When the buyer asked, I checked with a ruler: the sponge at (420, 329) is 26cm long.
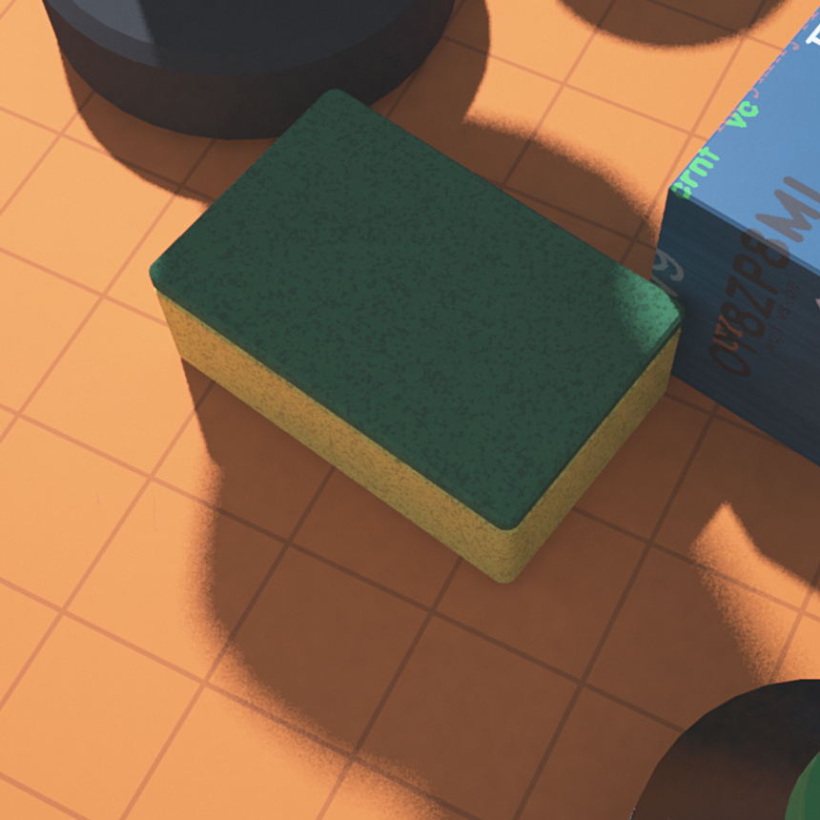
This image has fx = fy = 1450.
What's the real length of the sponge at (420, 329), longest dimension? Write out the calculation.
True size = 26.0 cm (given)
So the length is 26.0 cm.
